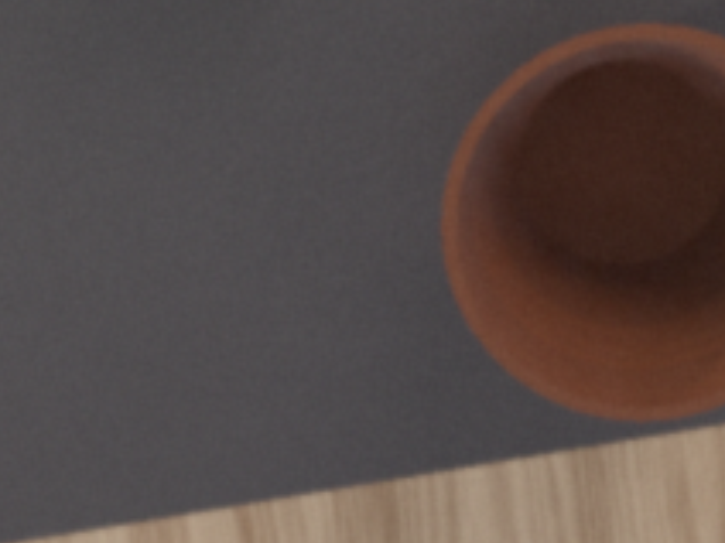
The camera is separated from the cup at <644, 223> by 14.4 in.
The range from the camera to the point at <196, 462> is 15.8 in.
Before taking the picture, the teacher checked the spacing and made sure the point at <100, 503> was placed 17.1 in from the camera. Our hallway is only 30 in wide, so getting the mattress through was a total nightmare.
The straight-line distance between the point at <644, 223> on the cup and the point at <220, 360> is 5 in.
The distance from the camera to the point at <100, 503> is 17.1 in.
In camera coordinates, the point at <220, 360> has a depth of 16.5 in.
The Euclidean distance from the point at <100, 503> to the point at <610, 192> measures 6.9 in.
